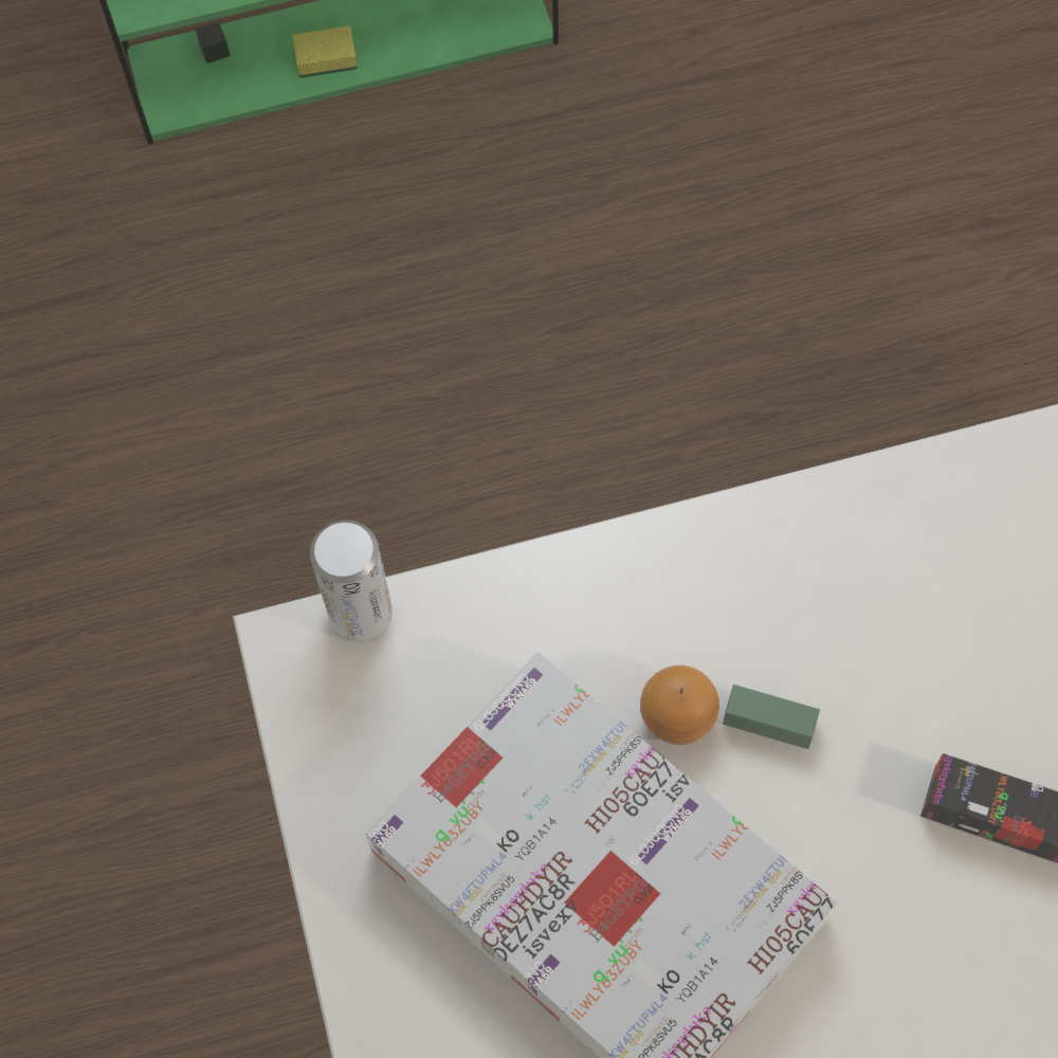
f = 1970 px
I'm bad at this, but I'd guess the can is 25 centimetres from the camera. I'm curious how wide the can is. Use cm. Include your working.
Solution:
Depth ≈ 152.9 cm
Endpoints: (321, 590), (383, 570)
Span in pixels = sqrt((383 - 321)^2 + (590 - 570)^2) = 65 px
Real span = depth * span in pixels / focal length = 152.9 * 65 / 1970 = 5.0 cm
